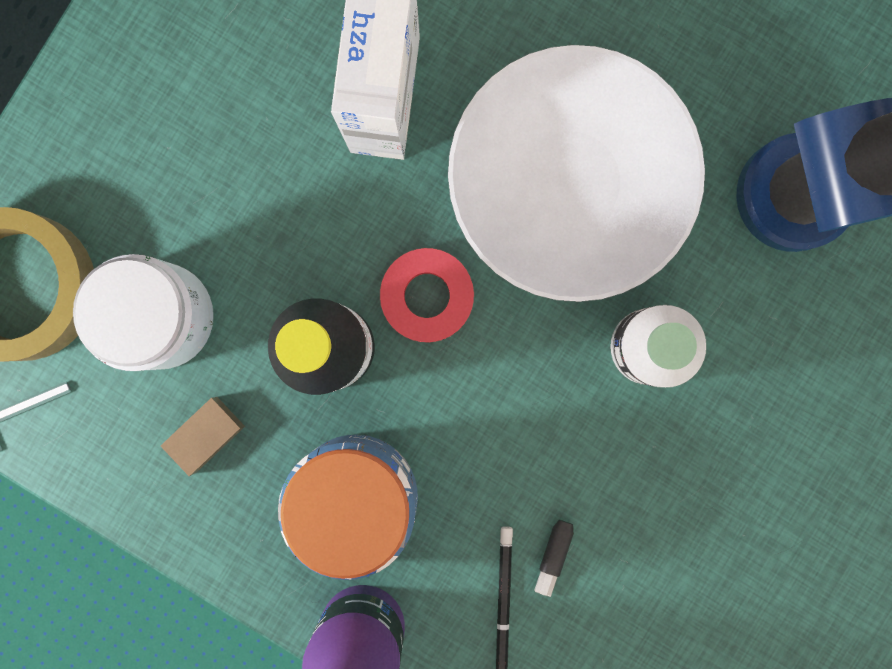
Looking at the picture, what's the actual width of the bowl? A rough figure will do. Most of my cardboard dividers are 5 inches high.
7 inches
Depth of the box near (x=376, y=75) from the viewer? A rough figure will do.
35 inches
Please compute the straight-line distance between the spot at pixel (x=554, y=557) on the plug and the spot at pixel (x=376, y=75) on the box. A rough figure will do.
15 inches
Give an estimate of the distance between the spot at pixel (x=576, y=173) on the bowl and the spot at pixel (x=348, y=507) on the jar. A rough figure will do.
12 inches
